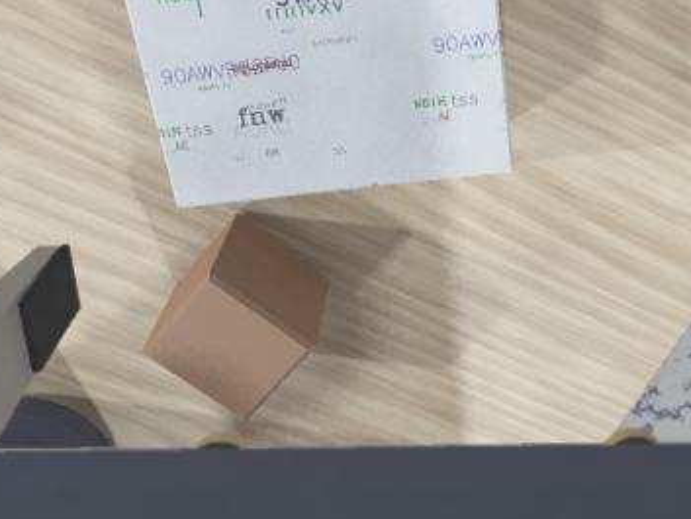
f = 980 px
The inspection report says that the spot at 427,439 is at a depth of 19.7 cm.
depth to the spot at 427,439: 19.7 cm.
